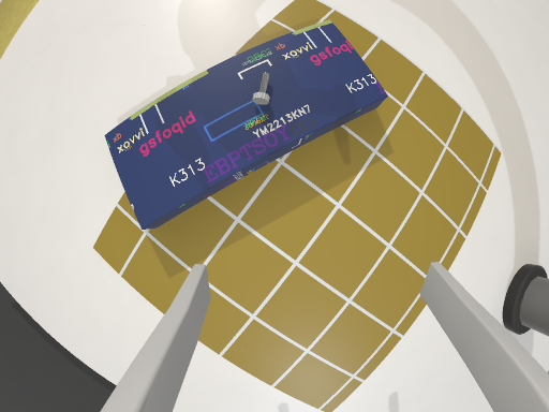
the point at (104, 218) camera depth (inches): 8
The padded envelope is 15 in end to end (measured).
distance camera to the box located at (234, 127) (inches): 7
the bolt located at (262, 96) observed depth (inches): 6.6
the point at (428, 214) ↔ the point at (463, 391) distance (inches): 9.7
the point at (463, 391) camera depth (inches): 7.9
